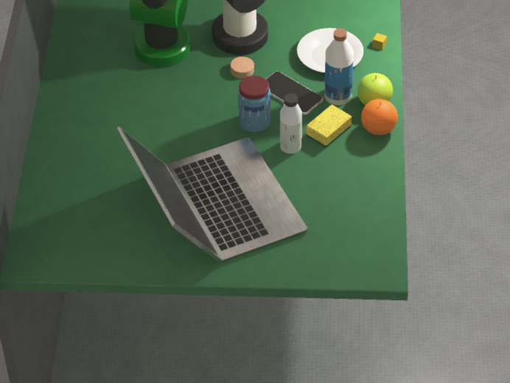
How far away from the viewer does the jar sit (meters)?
3.5 meters
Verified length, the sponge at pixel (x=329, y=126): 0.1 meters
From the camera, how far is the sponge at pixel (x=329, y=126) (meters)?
3.6 meters
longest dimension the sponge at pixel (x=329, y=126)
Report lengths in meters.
0.1 meters
